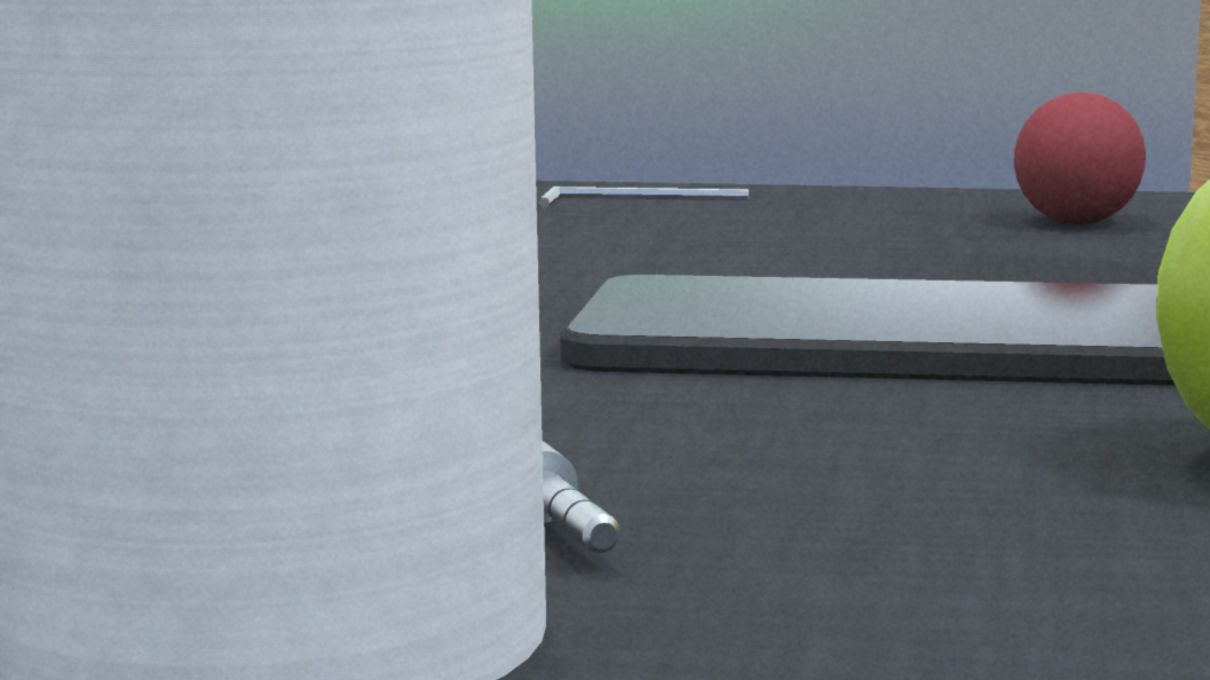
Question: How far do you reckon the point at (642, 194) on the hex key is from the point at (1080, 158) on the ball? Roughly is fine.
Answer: Roughly 15 centimeters.

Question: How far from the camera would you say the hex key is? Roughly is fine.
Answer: Roughly 73 centimeters.

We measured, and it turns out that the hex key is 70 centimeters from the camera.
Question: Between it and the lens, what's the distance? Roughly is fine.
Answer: 70 centimeters.

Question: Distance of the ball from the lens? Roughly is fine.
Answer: Roughly 63 centimeters.

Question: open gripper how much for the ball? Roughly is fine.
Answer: Roughly 4 centimeters.

